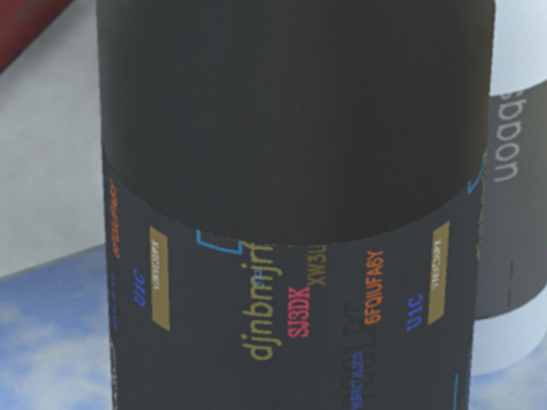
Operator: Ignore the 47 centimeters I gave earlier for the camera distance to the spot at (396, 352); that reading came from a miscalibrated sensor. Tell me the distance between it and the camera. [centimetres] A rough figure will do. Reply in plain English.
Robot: The z-distance from the camera to the spot at (396, 352) is 39 centimeters.
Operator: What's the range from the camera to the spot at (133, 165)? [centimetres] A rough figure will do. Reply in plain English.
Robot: The spot at (133, 165) has a depth from the camera of 38 centimeters.
